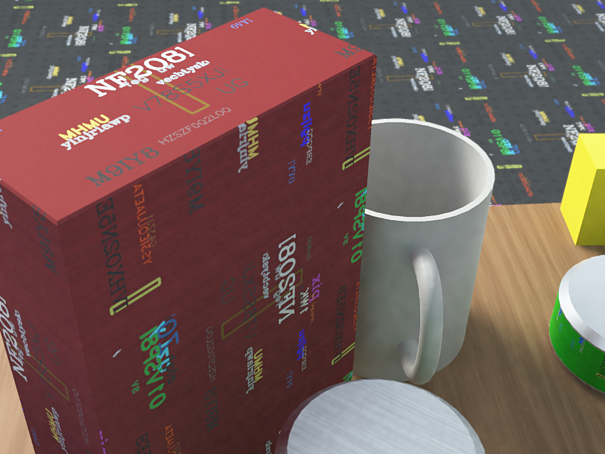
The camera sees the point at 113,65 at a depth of 268 cm.
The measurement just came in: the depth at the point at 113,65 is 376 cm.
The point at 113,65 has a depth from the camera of 376 cm.
